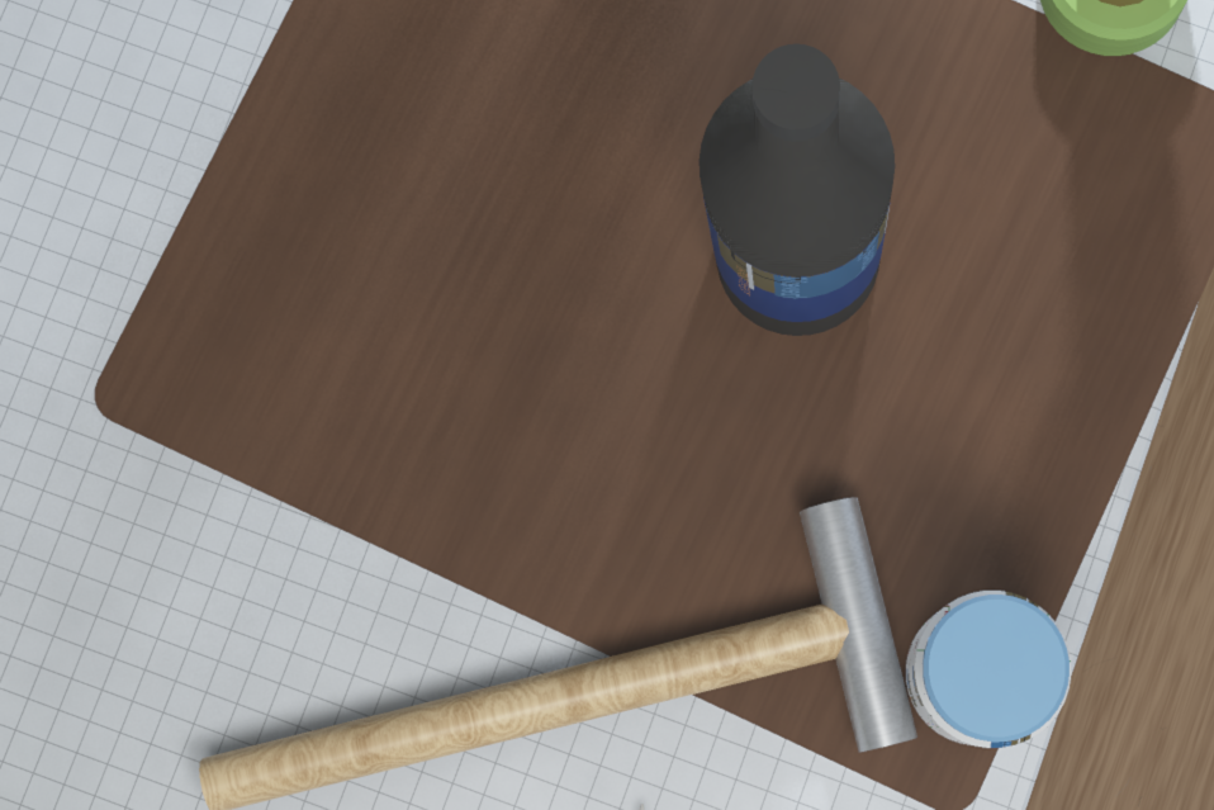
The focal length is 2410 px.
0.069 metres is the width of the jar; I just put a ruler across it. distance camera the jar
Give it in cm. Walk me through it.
Real size ≈ 6.9 cm (given)
Edge pixels: (906, 669), (1070, 669)
Size in the image = 1070 − 906 = 164 px
Distance = focal length × real size ÷ size in the image = 2410 × 6.9 ÷ 164 = 101.4 cm
